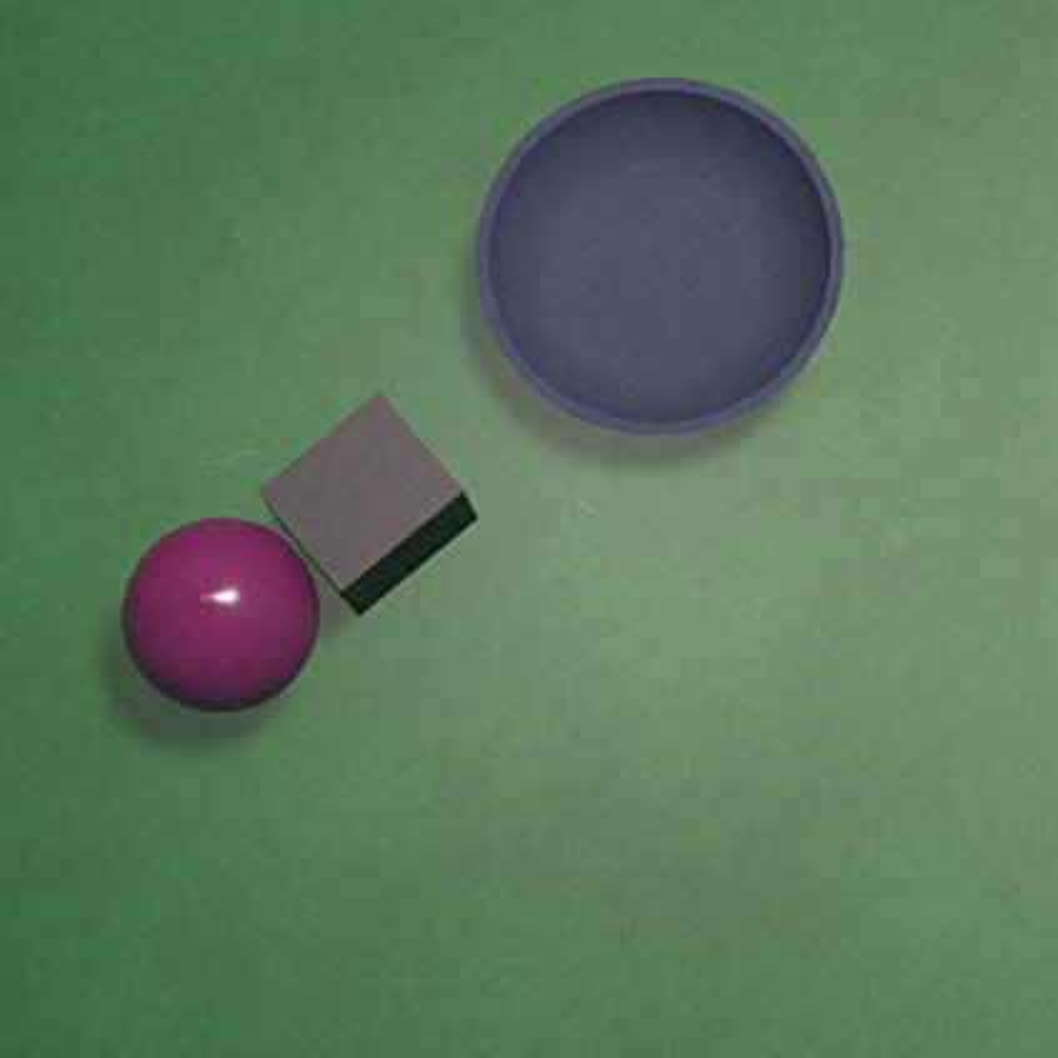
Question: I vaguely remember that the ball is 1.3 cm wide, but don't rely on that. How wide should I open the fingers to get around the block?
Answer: 3.4 cm

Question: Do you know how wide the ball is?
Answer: 4.2 cm

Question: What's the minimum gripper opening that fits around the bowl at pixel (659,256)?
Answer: 8.2 cm

